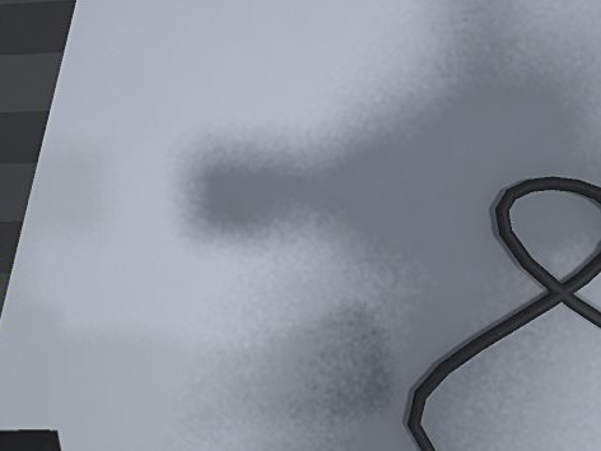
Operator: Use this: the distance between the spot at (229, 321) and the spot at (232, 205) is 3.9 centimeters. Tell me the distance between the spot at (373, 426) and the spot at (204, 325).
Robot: Straight line: 6.5 centimeters.
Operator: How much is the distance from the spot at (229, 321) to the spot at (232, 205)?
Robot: It comes to 3.9 centimeters.
